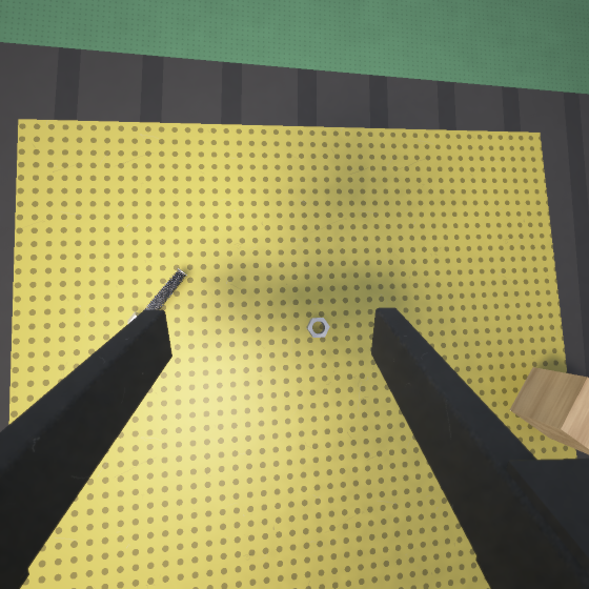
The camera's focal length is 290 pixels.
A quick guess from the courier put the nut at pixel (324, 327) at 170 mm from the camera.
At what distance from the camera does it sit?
193 mm
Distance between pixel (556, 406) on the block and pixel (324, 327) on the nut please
151 mm
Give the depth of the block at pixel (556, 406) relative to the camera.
180 mm
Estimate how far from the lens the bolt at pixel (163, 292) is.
181 mm
